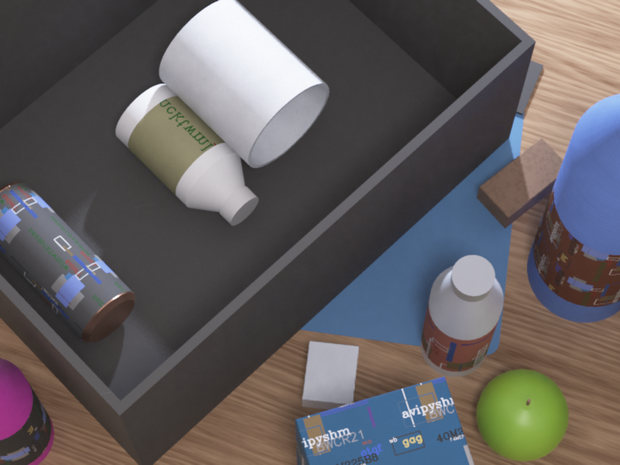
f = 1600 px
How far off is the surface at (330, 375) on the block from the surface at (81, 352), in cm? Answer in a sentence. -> The distance from the surface at (330, 375) on the block to the surface at (81, 352) is 19 cm.
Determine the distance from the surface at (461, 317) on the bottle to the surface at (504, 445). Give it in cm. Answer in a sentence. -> The distance from the surface at (461, 317) on the bottle to the surface at (504, 445) is 12 cm.
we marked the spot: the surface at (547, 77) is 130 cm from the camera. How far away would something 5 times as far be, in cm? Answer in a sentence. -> That would be 650 cm.
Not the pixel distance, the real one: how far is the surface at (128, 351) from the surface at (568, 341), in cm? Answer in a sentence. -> The Euclidean distance from the surface at (128, 351) to the surface at (568, 341) measures 33 cm.
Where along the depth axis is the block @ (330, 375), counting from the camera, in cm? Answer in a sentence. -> The block @ (330, 375) has a depth from the camera of 119 cm.
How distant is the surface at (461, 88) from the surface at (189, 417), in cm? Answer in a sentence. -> The Euclidean distance from the surface at (189, 417) to the surface at (461, 88) measures 34 cm.
